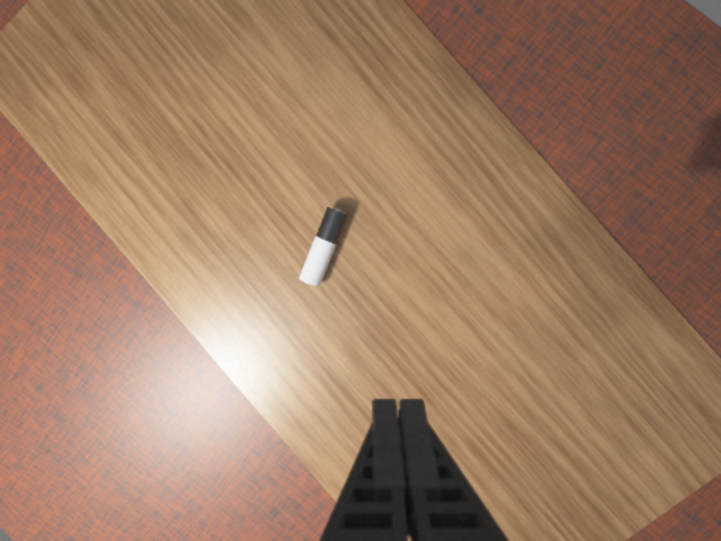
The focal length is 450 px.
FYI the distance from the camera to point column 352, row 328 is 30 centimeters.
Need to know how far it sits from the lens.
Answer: 30 centimeters
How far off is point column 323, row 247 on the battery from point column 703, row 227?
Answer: 23.2 centimeters
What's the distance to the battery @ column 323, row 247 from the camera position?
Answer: 28.4 centimeters
